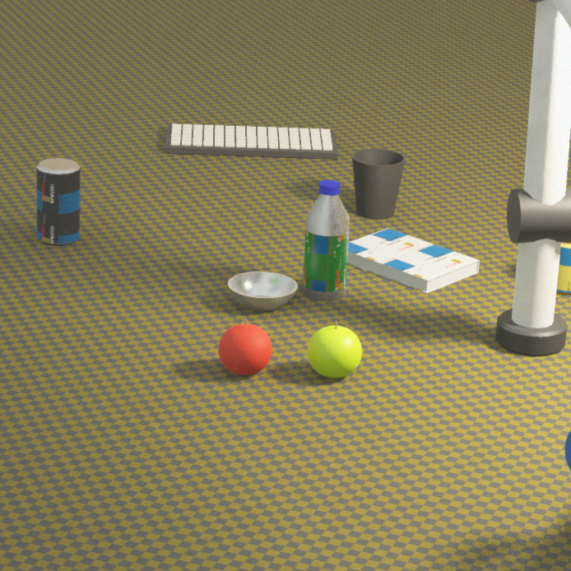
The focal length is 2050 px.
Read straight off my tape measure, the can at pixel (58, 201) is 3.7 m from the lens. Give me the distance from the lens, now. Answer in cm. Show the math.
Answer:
Depth = 370.0 cm (as stated)
No estimate is needed, so the answer is 370.0 cm.
